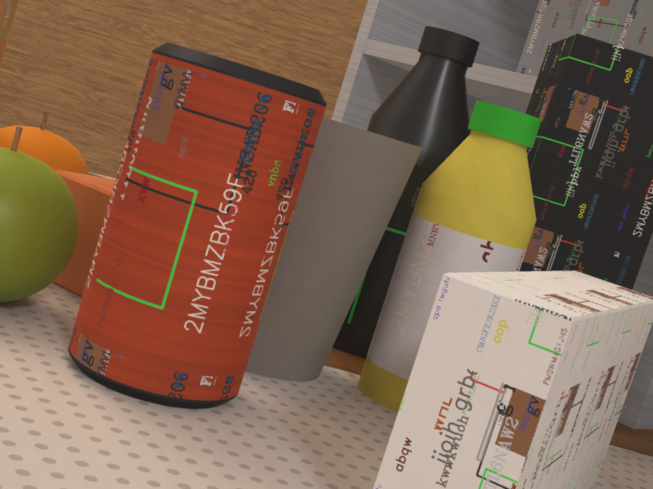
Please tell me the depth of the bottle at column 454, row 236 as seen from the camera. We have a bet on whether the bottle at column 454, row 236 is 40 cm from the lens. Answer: 43.8 cm.
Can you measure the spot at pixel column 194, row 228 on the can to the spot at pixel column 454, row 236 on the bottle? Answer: 13.4 cm.
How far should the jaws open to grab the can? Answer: 6.4 cm.
